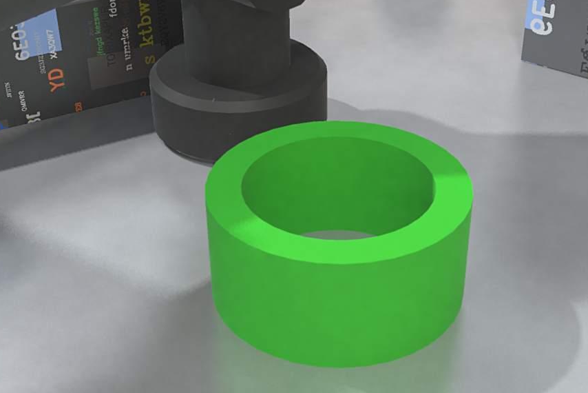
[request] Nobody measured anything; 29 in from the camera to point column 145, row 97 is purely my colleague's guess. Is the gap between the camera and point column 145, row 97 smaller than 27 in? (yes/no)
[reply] Yes
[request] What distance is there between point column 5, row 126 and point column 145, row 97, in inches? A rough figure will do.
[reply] 3 in
